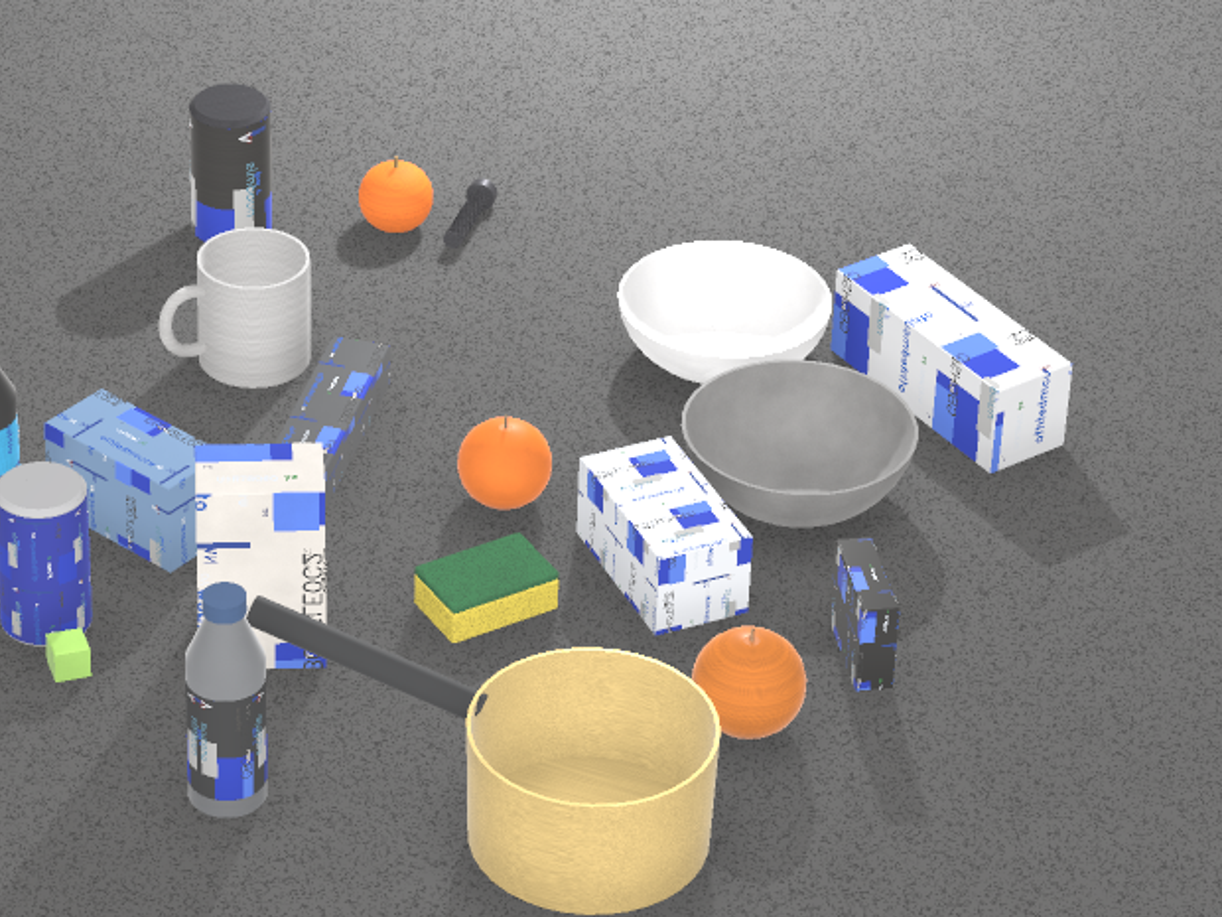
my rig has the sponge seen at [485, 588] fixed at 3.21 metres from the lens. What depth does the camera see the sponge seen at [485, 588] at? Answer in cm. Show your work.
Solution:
Distance from the camera ≈ 321.0 cm (from the question)
So the depth is 321.0 cm.
